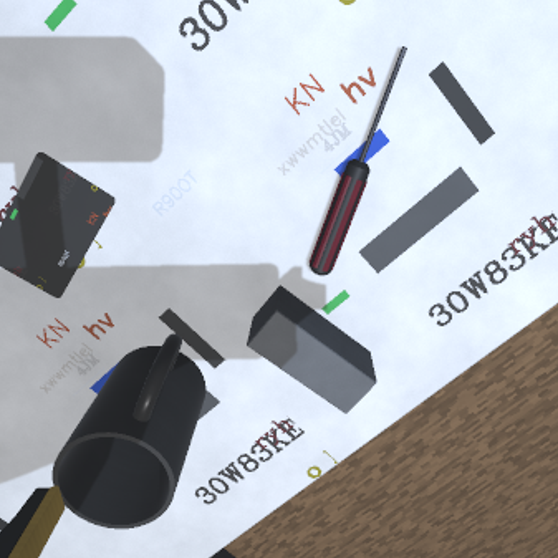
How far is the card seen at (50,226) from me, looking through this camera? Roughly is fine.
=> The card seen at (50,226) sits about 0.39 m away.
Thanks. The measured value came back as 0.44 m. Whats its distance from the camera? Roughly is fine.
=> Depth: 0.44 m.
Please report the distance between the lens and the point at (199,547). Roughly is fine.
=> Depth: 0.54 m.
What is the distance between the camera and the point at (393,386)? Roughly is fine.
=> 0.47 m from the camera.
